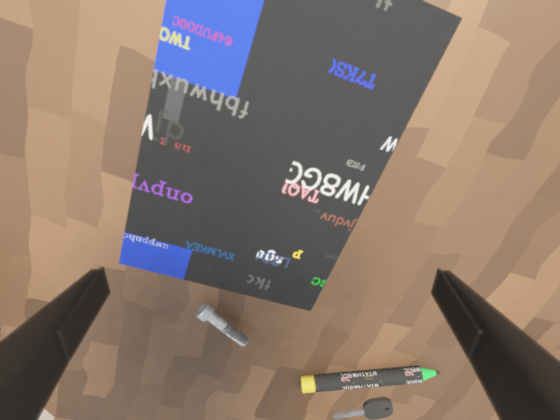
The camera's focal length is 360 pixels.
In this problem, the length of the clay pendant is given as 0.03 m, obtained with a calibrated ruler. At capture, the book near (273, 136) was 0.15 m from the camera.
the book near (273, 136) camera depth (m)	0.15
